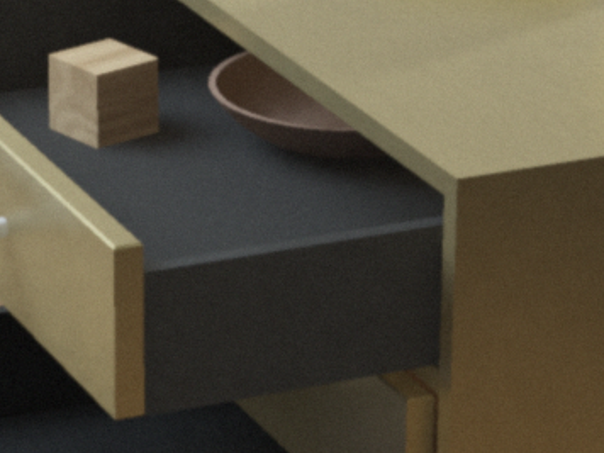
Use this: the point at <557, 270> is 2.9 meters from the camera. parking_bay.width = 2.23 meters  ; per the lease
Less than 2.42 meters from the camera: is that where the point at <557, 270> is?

no

